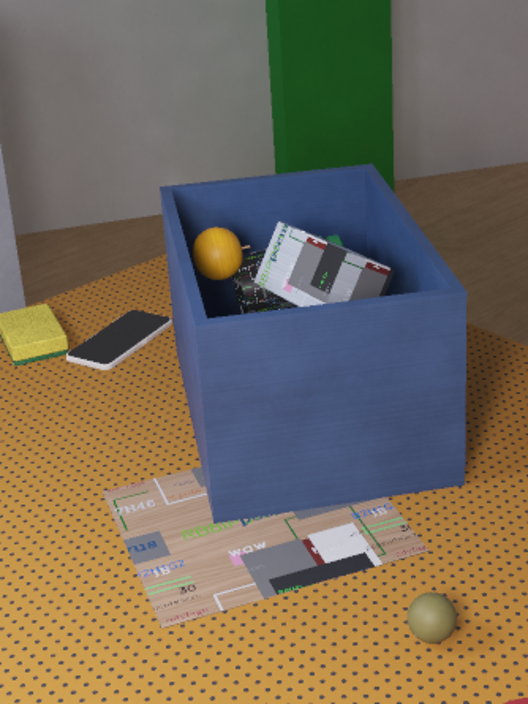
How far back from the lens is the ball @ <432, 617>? About 41.9 inches from the camera.
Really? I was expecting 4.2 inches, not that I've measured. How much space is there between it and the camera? Approximately 41.9 inches.
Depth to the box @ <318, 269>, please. About 51 inches from the camera.
